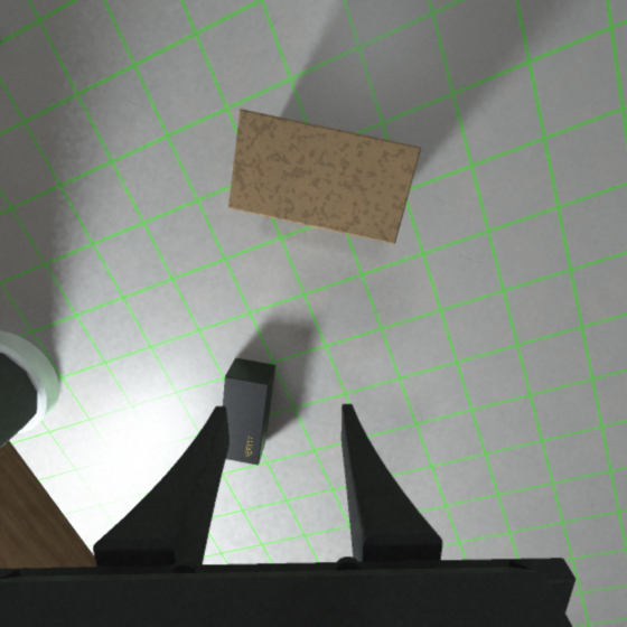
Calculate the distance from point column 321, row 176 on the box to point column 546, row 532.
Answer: Approx. 37.2 centimetres
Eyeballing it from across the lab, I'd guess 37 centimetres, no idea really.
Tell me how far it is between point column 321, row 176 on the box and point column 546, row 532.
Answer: Approx. 37.2 centimetres
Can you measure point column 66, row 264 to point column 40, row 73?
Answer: Approx. 12.9 centimetres
